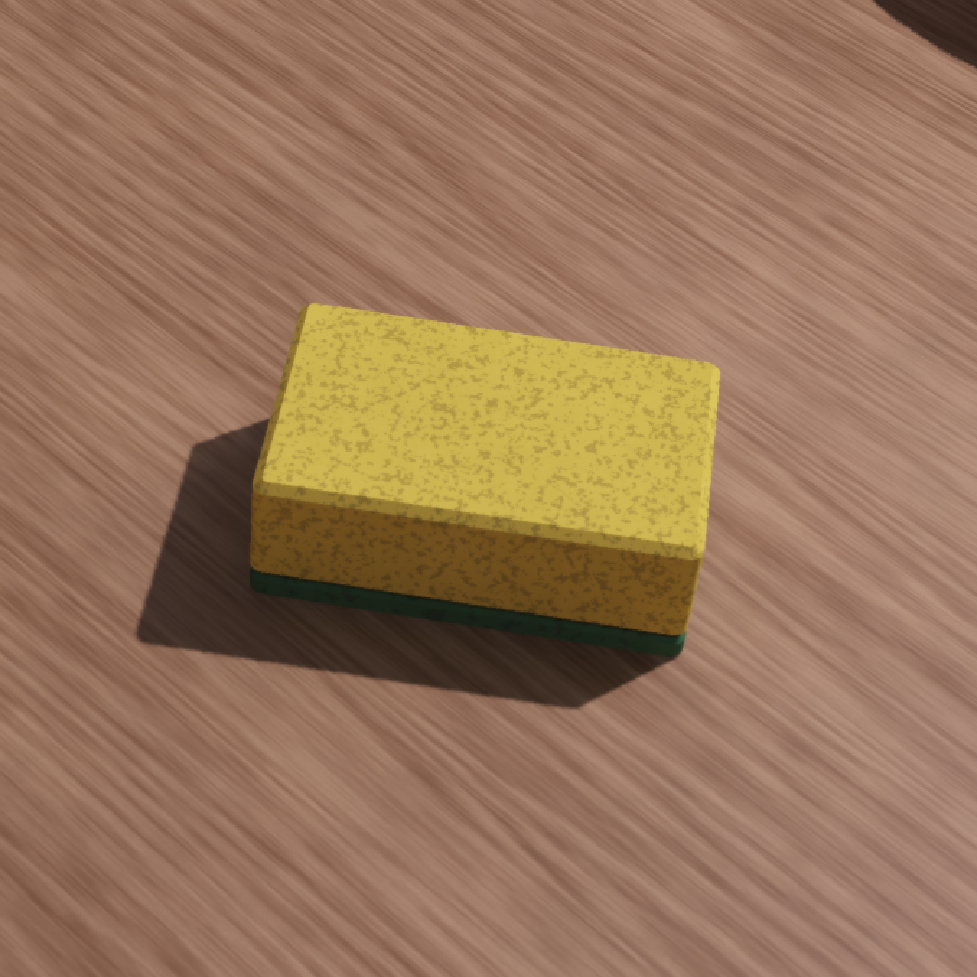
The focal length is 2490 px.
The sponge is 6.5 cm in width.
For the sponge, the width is 6.5 cm.
